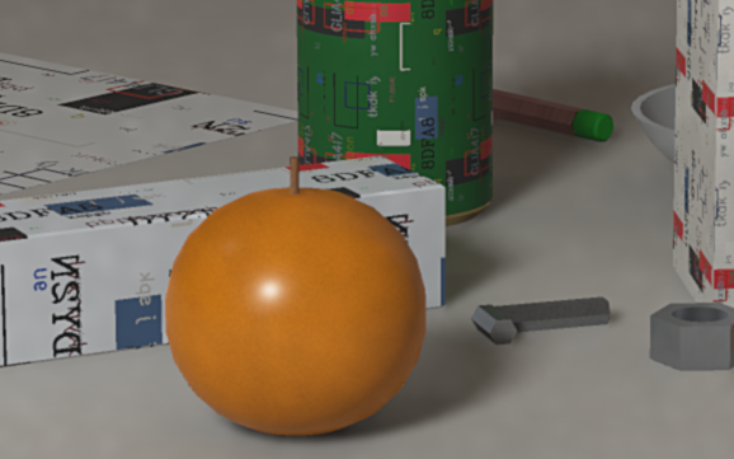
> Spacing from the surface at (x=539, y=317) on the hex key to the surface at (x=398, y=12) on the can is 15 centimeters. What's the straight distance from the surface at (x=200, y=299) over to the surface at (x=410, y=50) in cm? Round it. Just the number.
26
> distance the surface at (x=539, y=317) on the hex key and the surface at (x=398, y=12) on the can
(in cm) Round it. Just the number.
15
